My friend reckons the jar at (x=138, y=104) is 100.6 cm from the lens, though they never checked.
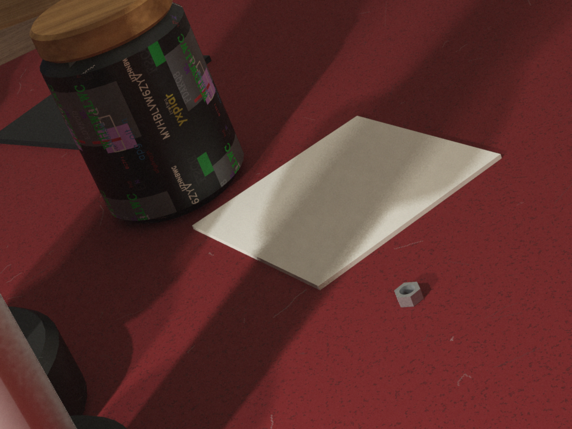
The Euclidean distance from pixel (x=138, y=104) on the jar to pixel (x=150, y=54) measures 2.4 cm.
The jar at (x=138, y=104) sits 57.4 cm from the camera.
